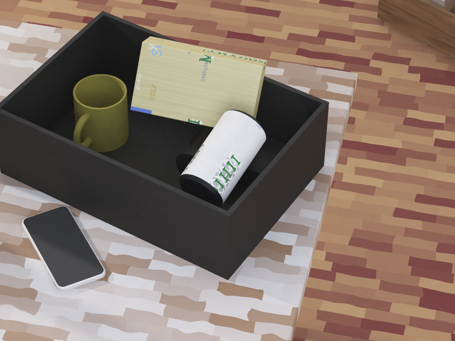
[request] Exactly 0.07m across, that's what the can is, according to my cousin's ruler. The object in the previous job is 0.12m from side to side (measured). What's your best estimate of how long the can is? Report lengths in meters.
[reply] 0.14
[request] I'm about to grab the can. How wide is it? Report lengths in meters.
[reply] 0.07
